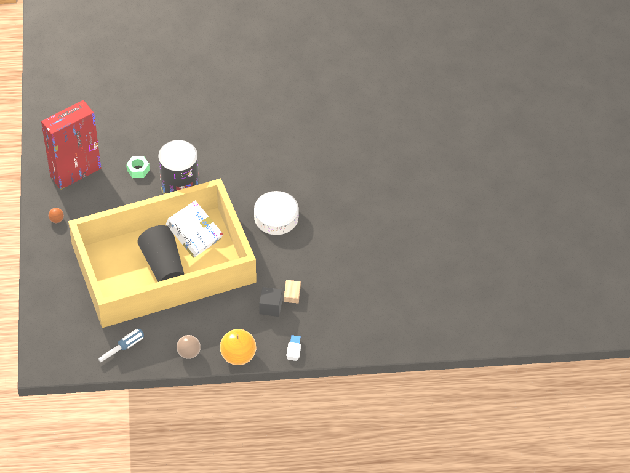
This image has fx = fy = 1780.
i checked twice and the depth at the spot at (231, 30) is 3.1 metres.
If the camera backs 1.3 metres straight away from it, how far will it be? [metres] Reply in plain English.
That would be 4.4 metres.
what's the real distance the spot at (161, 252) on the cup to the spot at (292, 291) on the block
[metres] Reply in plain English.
Straight line: 0.2 metres.
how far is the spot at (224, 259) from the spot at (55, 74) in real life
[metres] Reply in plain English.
I get 0.5 metres.
